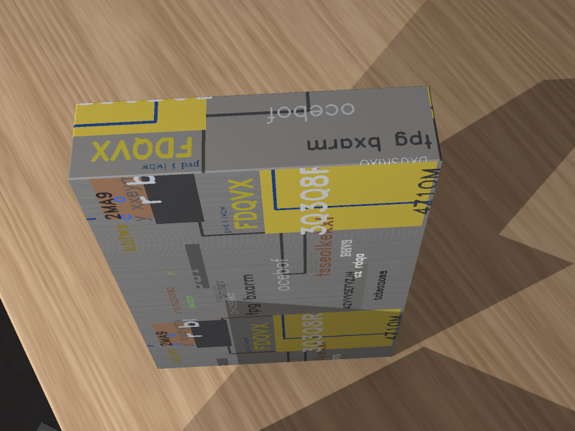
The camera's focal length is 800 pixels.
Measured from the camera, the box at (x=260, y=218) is 462 mm away.
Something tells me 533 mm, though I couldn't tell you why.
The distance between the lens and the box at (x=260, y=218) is 462 mm.
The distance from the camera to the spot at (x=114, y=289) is 708 mm.
